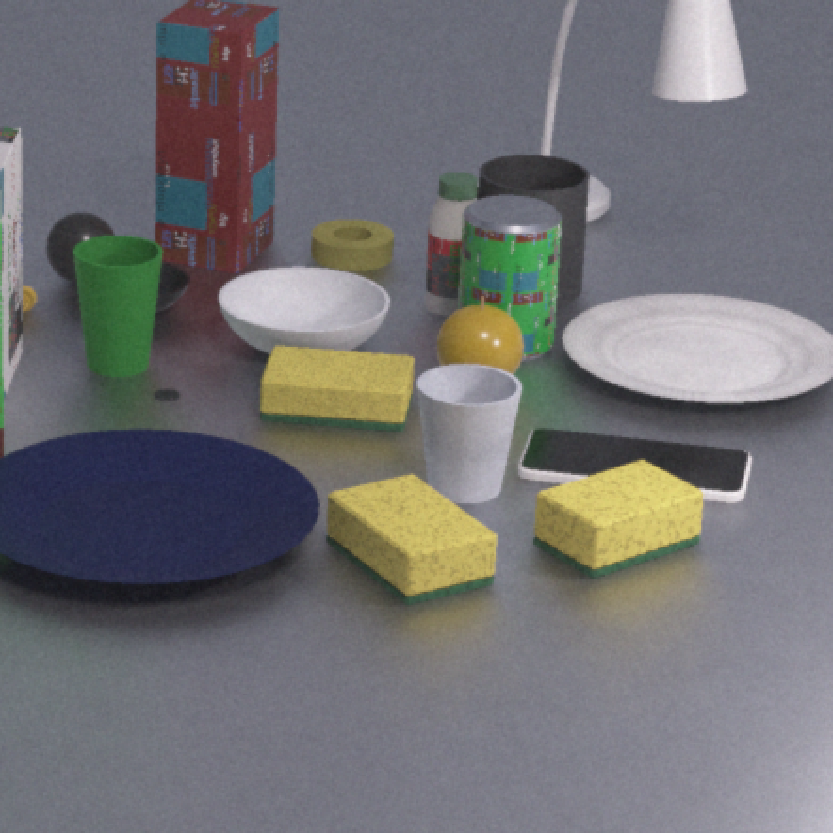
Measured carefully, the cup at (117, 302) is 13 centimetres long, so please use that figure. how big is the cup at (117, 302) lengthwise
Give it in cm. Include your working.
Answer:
Physical span = 13.0 cm (as stated)
So the length is 13.0 cm.
